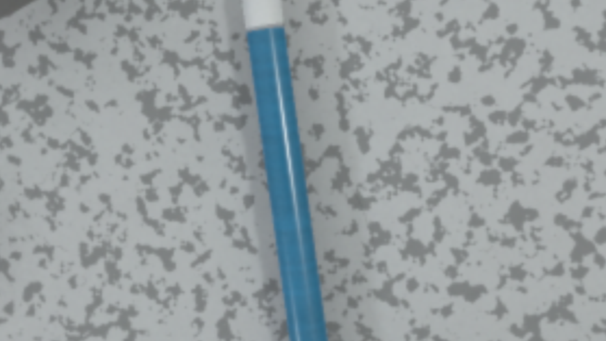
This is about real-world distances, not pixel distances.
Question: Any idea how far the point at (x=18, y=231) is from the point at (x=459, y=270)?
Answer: 11.8 cm

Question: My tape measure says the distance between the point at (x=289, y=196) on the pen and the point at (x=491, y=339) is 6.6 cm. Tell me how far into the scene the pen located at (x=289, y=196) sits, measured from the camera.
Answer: 20.1 cm

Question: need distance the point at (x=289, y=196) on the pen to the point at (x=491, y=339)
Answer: 6.6 cm

